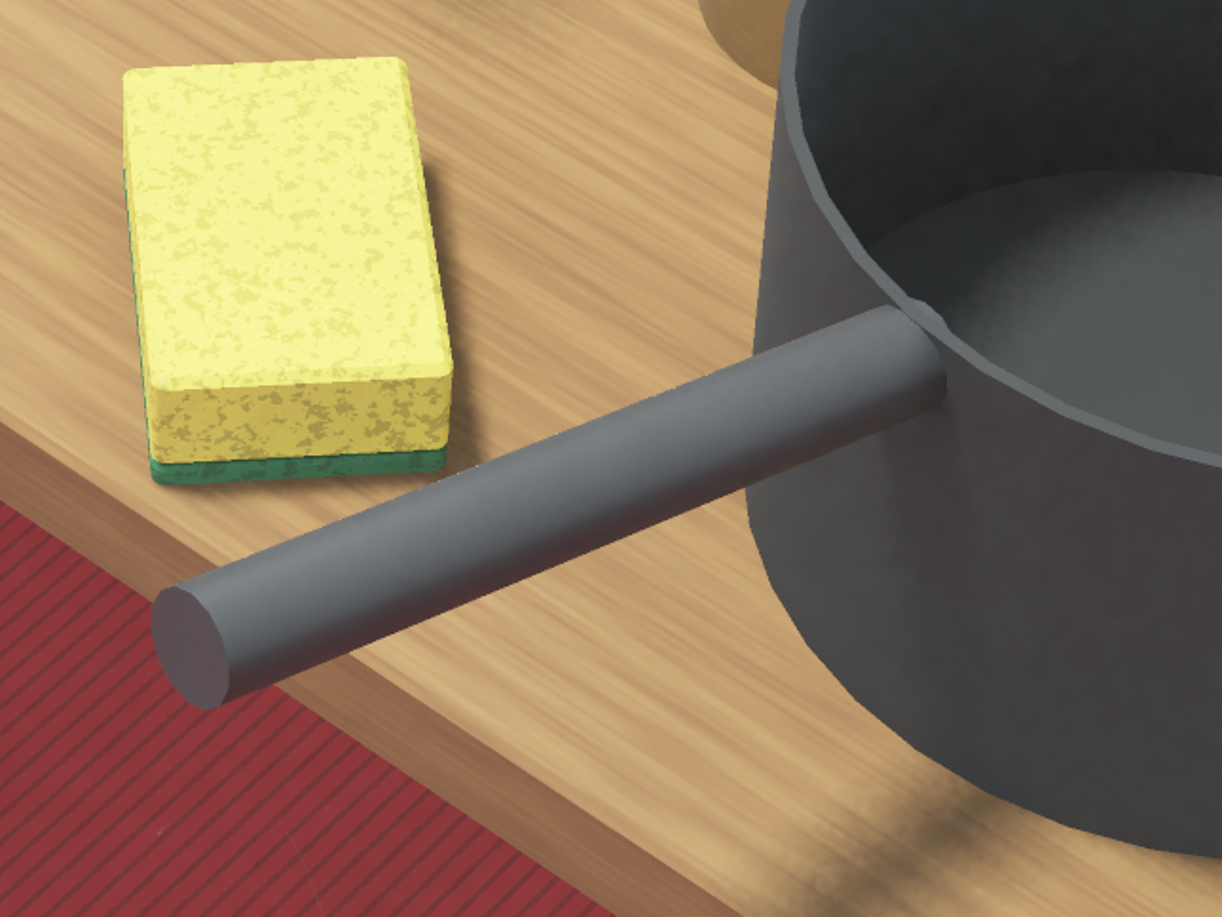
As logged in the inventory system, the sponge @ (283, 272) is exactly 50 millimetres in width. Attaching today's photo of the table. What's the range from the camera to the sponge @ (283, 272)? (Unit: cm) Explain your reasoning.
Physical size = 5.0 cm (as stated)
Edge pixels: (133, 283), (435, 256)
Size in the image = √((435 − 133)² + (283 − 256)²) = 303 px
Focal length ≈ 4640 px
Distance = focal length × physical size ÷ size in the image = 4640 × 5.0 ÷ 303 = 76.6 cm
